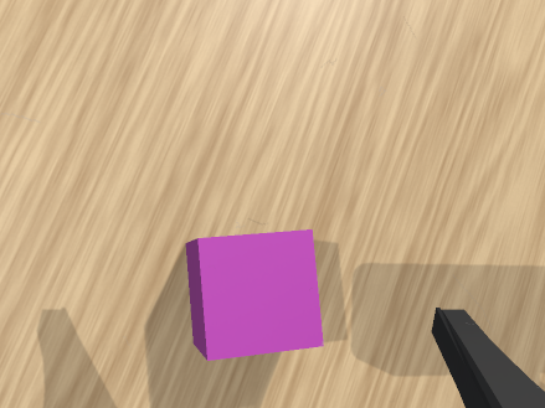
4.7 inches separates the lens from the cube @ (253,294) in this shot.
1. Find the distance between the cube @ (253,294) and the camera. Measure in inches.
4.7 inches.
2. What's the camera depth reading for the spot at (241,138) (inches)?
5.9 inches.
